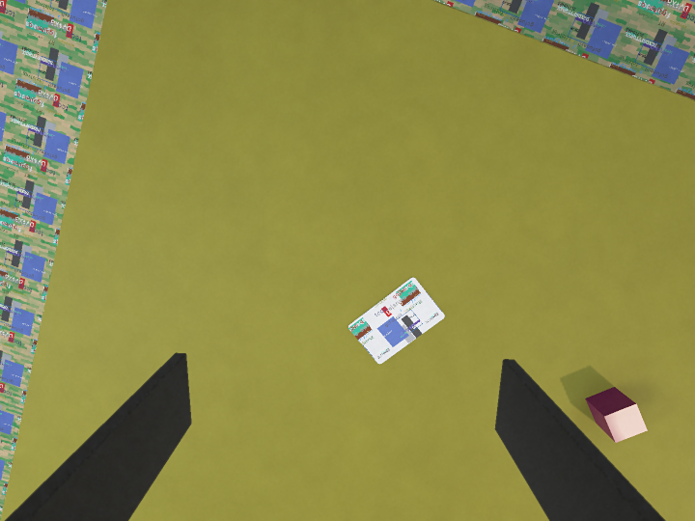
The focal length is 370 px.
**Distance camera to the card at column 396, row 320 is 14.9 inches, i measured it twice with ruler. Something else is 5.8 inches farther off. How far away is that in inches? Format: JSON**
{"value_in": 20.7}

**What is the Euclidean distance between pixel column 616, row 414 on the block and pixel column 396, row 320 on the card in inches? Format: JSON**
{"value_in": 8.9}

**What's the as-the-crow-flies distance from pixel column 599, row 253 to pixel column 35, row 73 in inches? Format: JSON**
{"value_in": 55.7}

